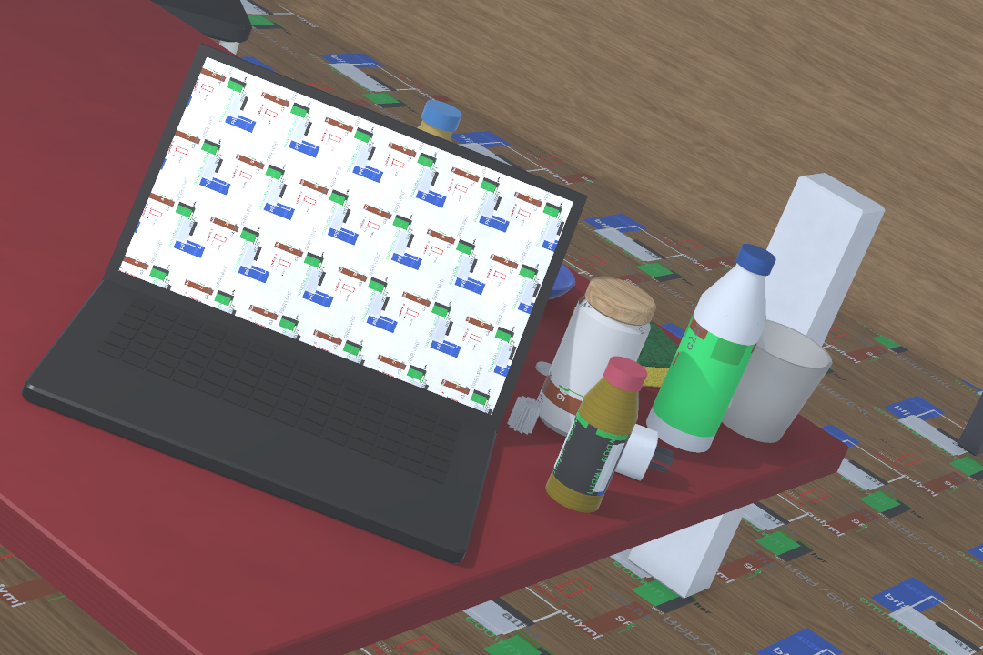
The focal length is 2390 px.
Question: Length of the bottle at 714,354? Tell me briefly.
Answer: around 0.18 metres

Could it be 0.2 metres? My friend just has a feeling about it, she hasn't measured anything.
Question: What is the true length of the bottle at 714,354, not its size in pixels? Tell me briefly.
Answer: About 0.18 metres.

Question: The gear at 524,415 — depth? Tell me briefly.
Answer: Estimated at 1.87 metres.

